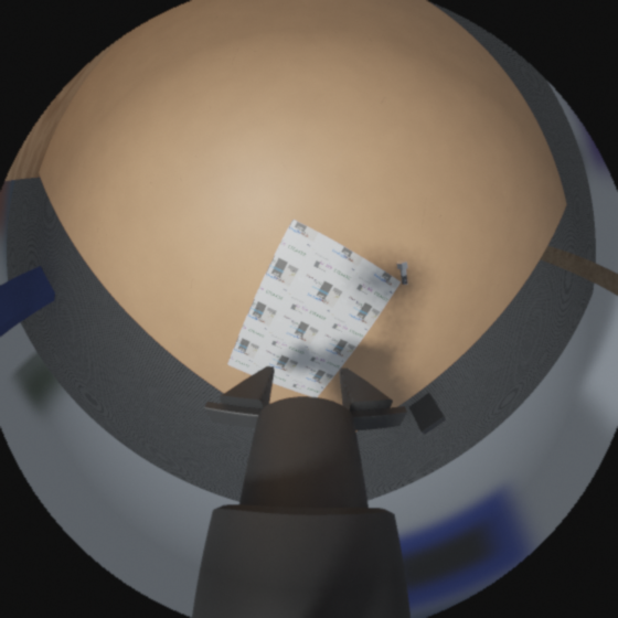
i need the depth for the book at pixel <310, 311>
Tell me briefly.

The depth is 23.3 cm.

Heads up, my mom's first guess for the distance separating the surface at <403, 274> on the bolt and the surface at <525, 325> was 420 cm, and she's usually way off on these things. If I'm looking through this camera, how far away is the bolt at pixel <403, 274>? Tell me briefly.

22.1 cm or so.

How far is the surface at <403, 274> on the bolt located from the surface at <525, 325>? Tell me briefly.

The distance is about 235.7 cm.

